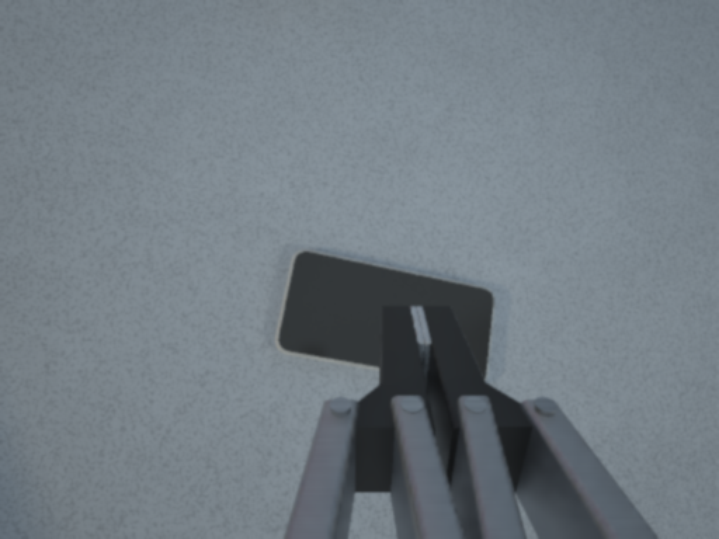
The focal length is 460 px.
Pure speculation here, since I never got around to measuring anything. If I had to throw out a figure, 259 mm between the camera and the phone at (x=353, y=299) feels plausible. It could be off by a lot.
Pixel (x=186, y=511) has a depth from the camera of 277 mm.
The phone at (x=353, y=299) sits 313 mm from the camera.
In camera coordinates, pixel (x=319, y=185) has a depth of 333 mm.
